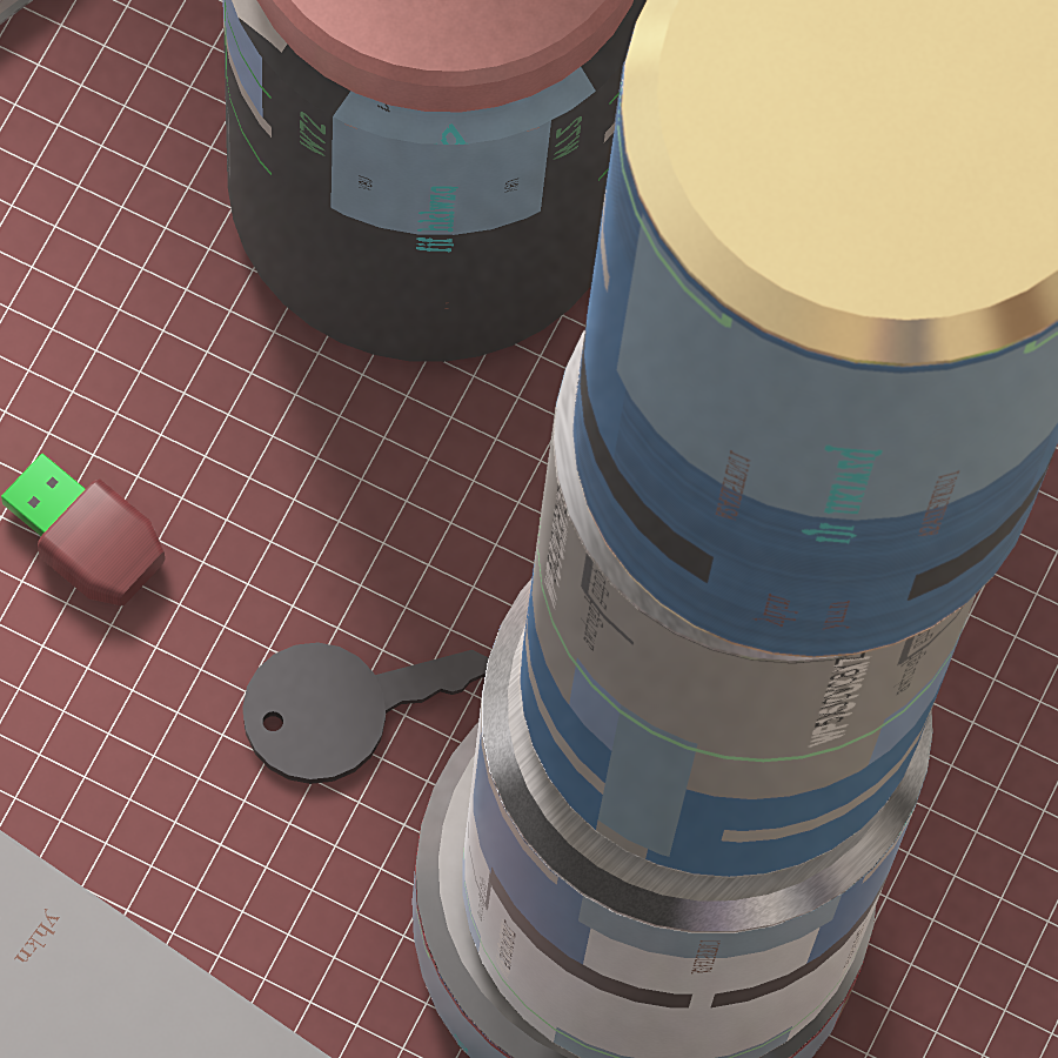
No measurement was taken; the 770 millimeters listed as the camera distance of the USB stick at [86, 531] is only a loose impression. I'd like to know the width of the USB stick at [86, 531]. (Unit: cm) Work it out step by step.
Depth ≈ 102.1 cm
Edge pixels: (51, 567), (114, 490)
Size in pixels = √((114 − 51)² + (567 − 490)²) = 99 px
Focal length ≈ 5320 px
Real size = depth × size in pixels ÷ focal length = 102.1 × 99 ÷ 5320 = 1.9 cm
